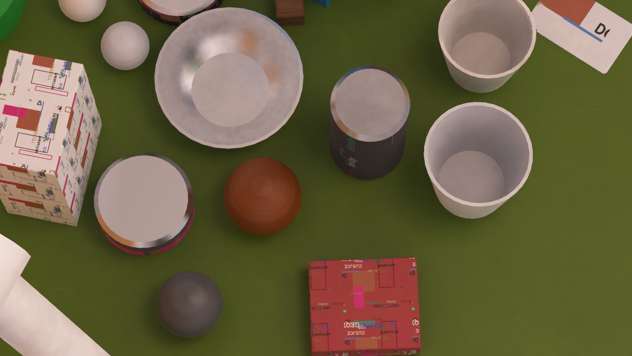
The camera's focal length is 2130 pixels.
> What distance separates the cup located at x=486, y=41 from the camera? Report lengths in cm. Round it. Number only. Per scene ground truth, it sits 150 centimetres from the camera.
150
